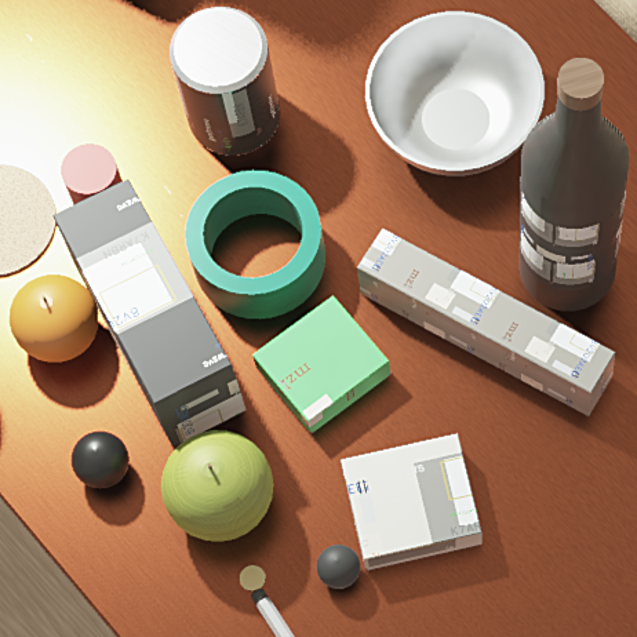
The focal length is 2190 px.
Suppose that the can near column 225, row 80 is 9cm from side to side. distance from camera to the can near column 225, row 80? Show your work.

Real size = 9.0 cm, as given
Endpoints: (179, 90), (272, 71)
Size in pixels = √((272 − 179)² + (90 − 71)²) = 95 px
Depth = focal length × real size / size in pixels = 2190 × 9.0 / 95 = 207.5 cm
